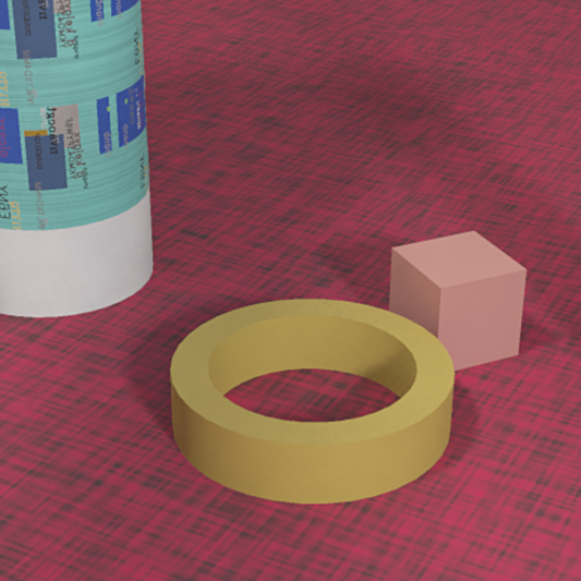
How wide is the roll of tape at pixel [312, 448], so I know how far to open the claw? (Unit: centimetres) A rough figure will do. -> 10 cm.
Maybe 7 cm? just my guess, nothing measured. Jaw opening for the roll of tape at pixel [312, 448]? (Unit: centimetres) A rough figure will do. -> 10 cm.
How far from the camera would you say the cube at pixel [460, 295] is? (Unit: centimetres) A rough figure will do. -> 53 cm.
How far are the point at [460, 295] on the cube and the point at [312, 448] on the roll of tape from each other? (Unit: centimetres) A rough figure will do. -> 11 cm.
